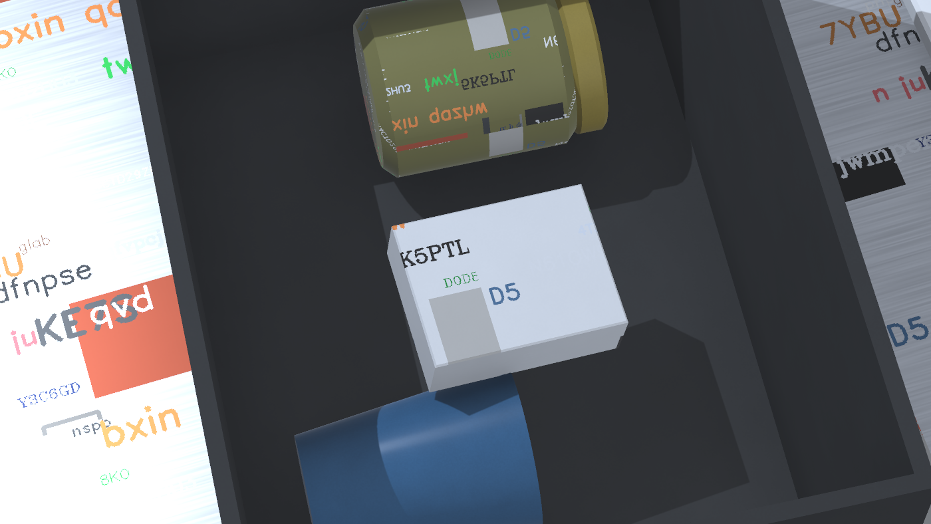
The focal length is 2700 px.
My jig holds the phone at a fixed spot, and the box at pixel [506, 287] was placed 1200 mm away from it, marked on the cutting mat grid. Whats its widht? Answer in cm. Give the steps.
Depth ~ 120.0 cm (from the question)
Edge pixels: (404, 310), (608, 262)
Size in pixels = sqrt((608 - 404)**2 + (310 - 262)**2) = 210 px
Actual size = depth * size in pixels / focal length = 120.0 * 210 / 2700 = 9.3 cm
